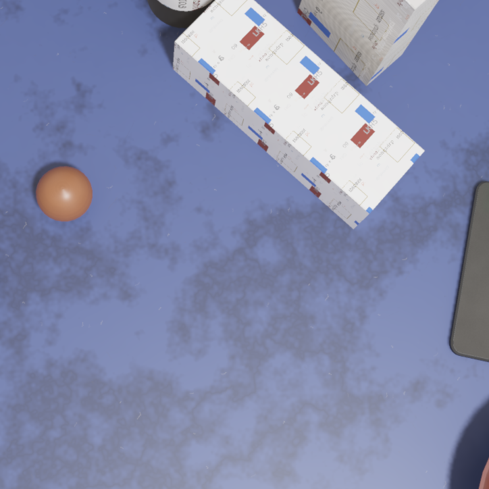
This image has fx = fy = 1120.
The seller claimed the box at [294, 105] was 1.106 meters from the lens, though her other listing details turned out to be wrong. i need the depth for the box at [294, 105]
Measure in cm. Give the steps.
Physical span ~ 19.7 cm
Opposite edges: (196, 19), (389, 190)
Span in pixels = sqrt((389 - 196)**2 + (190 - 19)**2) = 258 px
Distance = focal length * physical span / span in pixels = 1120 * 19.7 / 258 = 85.5 cm
